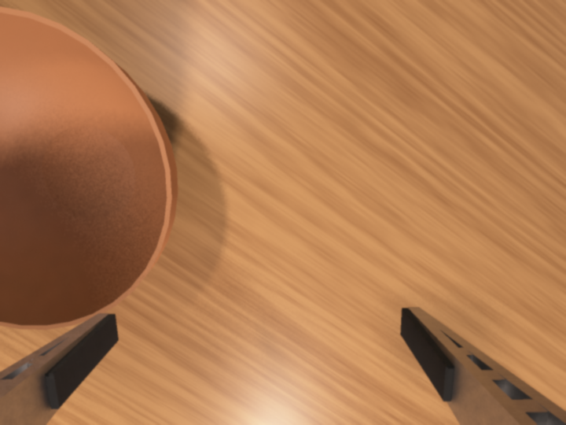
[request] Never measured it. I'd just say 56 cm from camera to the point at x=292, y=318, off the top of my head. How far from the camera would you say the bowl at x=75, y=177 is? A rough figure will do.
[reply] 27 cm
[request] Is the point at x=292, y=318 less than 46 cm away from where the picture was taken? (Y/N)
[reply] Y
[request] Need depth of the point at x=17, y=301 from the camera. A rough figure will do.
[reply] 23 cm
